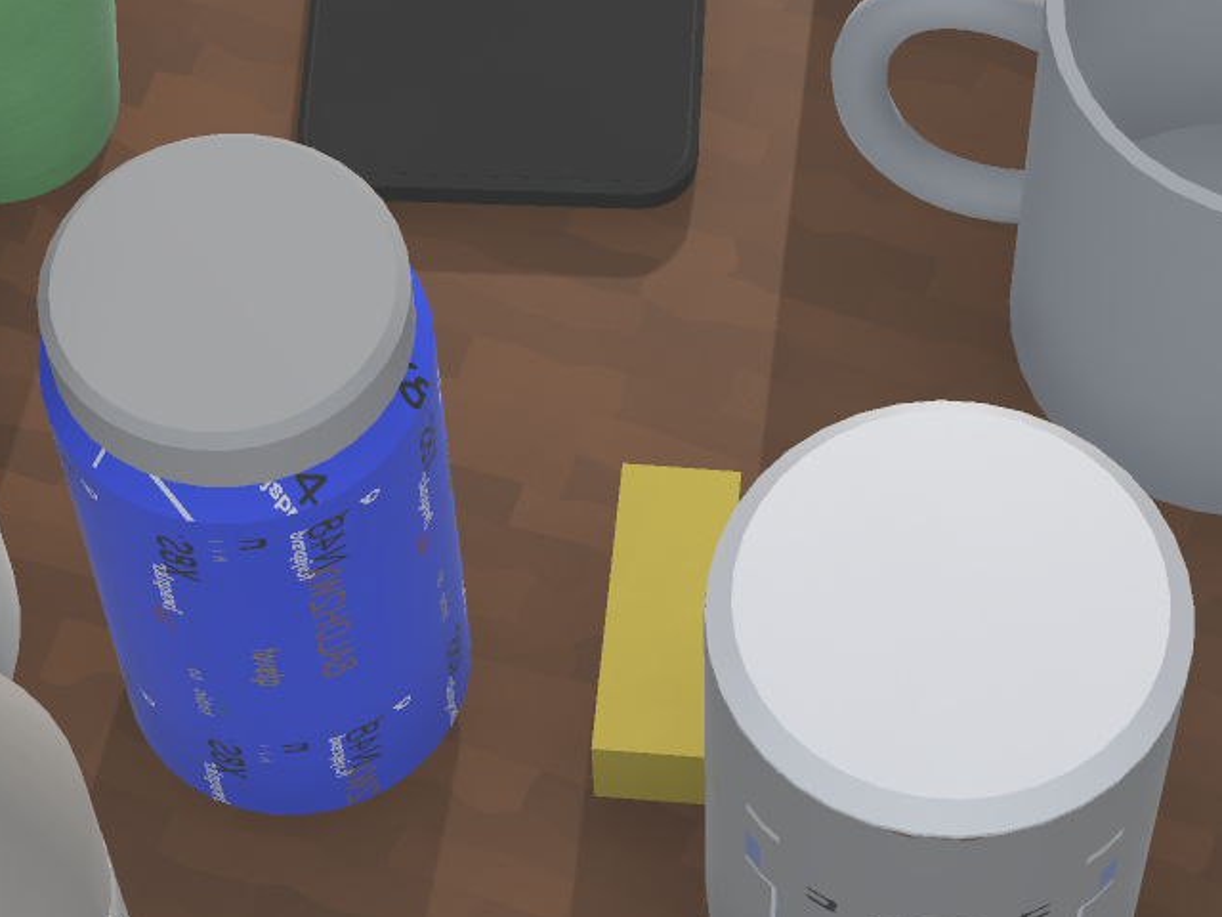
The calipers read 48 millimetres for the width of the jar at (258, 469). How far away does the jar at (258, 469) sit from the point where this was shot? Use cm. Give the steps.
Actual span ≈ 4.8 cm (as stated)
Endpoints: (71, 497), (446, 450)
Span in the image = √((446 - 71)² + (497 - 450)²) = 378 px
Focal length ≈ 4090 px
Distance = focal length × actual span / span in the image = 4090 × 4.8 / 378 = 51.9 cm
